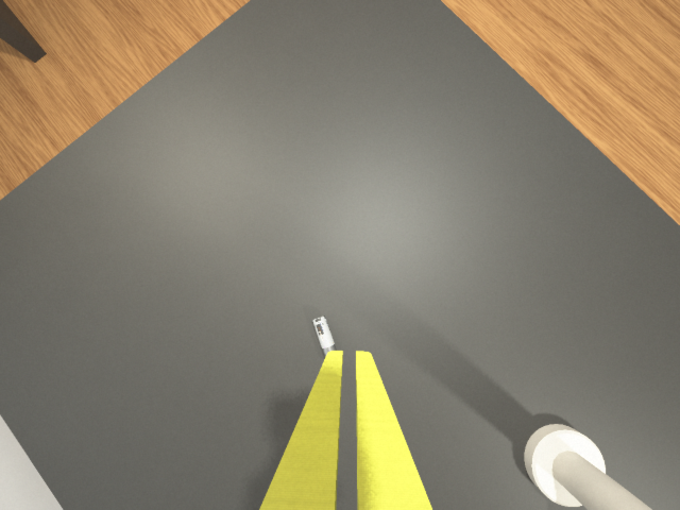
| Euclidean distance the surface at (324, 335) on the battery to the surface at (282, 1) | 52.9 cm. |
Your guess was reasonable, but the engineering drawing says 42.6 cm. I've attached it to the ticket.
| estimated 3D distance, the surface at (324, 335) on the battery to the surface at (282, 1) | 42.6 cm. |
